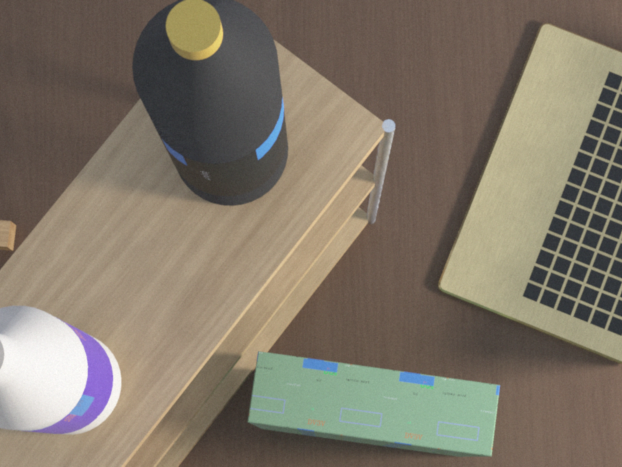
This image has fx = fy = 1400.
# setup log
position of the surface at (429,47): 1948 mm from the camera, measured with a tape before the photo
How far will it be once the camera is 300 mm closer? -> That would be 1648 mm.
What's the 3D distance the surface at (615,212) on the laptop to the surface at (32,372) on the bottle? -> Straight line: 1055 mm.
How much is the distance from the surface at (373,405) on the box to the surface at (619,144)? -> Straight line: 613 mm.
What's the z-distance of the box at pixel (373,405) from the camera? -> 1512 mm from the camera.
